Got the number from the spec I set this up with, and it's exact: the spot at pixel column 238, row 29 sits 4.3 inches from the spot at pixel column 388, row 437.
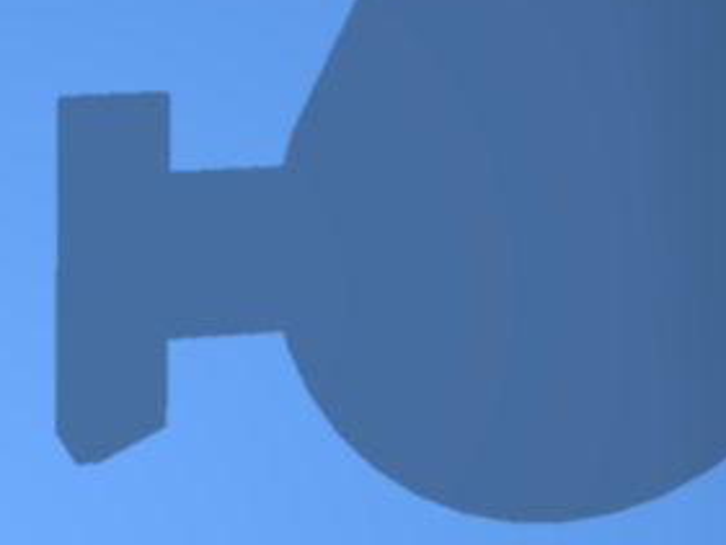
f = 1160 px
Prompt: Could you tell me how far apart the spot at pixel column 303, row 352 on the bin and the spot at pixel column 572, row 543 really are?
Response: 3.5 inches

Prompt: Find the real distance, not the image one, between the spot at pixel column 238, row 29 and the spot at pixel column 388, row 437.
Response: 4.3 inches

